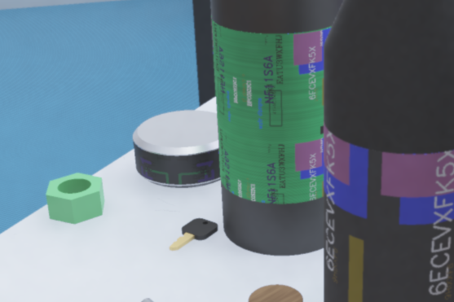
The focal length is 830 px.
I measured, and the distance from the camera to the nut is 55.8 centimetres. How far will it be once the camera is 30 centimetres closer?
25.8 centimetres.
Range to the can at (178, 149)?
59.6 centimetres.
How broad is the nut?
3.7 centimetres.
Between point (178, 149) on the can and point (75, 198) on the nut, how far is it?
8.2 centimetres.
